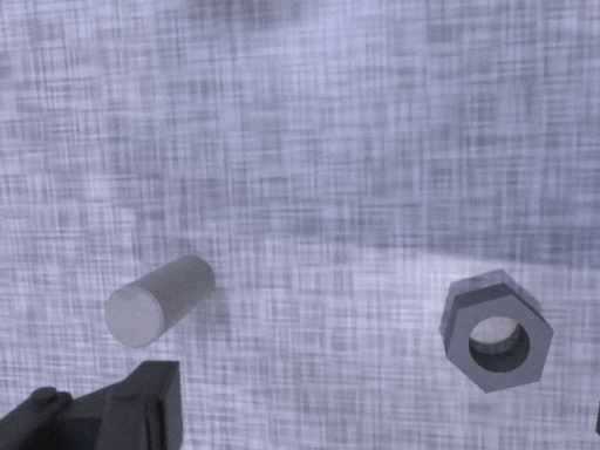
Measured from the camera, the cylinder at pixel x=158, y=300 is 17.6 centimeters away.
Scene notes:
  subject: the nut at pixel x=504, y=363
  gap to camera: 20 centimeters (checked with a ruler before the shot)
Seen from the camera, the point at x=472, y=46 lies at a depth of 19.5 centimeters.
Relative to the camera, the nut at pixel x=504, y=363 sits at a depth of 20 centimeters.
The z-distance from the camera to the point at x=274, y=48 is 20.8 centimeters.
